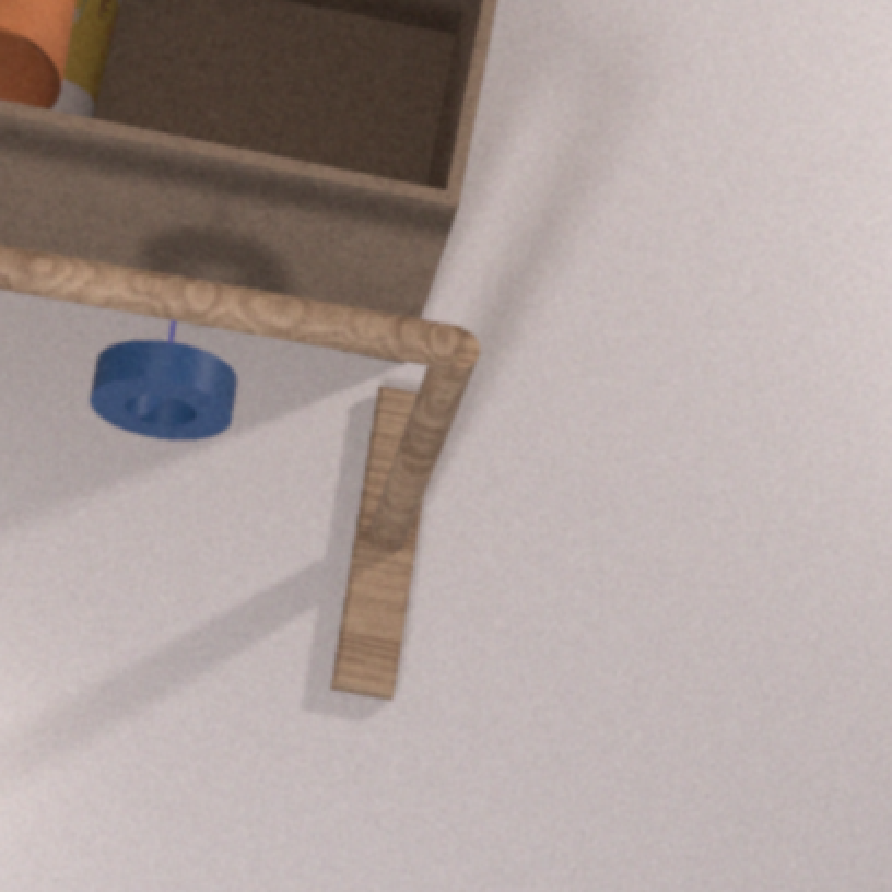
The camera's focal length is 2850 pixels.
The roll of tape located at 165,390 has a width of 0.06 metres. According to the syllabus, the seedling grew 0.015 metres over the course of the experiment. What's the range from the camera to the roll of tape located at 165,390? Depth: 1.22 metres.
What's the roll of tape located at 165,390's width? According to the information above, 0.06 metres.
